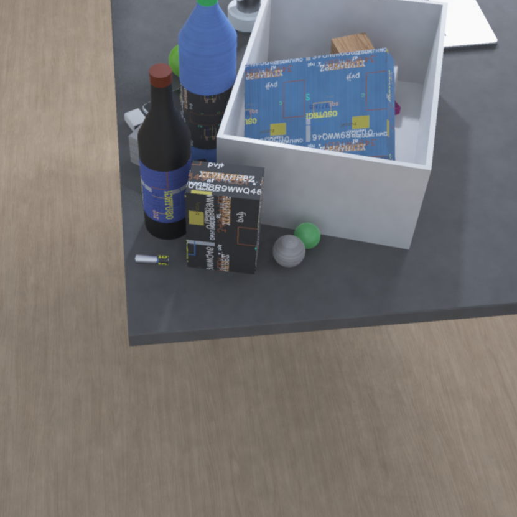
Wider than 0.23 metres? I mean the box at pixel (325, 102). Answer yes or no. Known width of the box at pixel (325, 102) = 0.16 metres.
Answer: no
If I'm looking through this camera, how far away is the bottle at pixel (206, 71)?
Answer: approximately 1.45 metres
